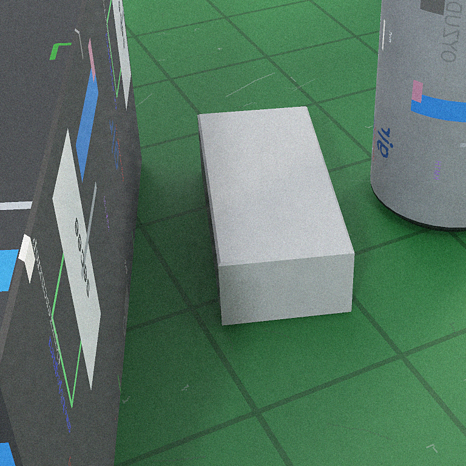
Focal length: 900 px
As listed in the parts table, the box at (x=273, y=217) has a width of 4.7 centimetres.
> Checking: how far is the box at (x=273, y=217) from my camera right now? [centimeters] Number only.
32
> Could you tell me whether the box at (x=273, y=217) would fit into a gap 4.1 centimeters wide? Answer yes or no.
no
